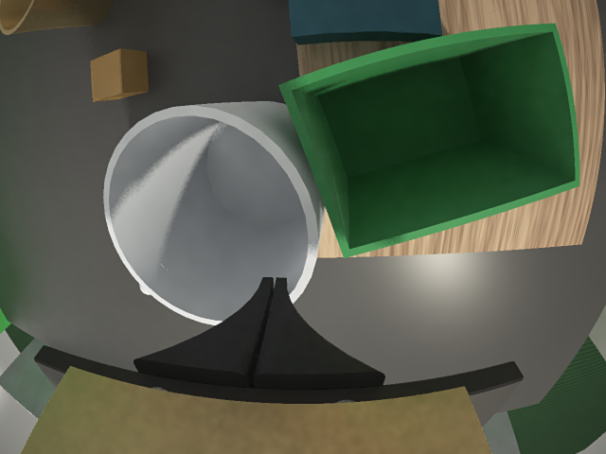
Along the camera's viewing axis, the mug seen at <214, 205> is 17.6 cm out.
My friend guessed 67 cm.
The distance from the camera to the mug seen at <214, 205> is 17.6 cm.
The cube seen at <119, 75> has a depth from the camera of 13.1 cm.
